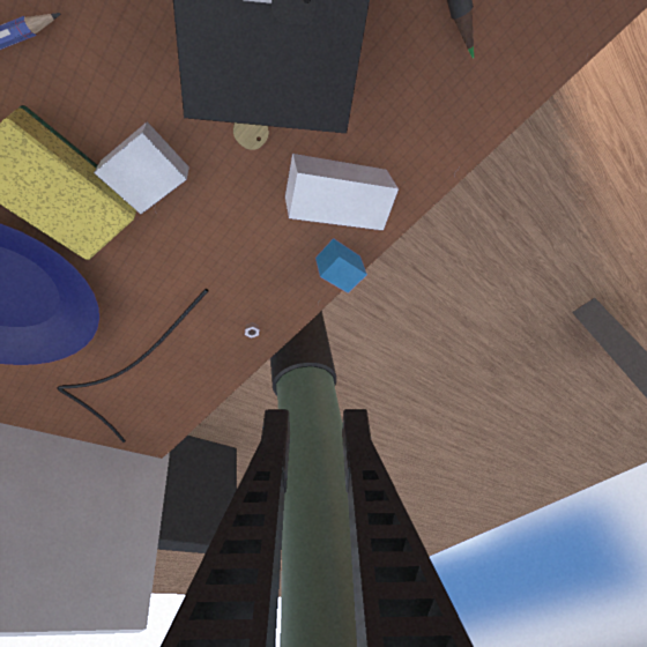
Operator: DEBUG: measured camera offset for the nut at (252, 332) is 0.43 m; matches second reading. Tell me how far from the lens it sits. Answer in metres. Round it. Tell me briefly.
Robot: The depth is 0.43 m.
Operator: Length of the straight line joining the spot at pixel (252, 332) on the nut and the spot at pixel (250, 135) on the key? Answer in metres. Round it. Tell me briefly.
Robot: Straight line: 0.2 m.
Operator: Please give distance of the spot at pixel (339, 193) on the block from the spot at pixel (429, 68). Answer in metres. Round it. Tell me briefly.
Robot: Straight line: 0.1 m.
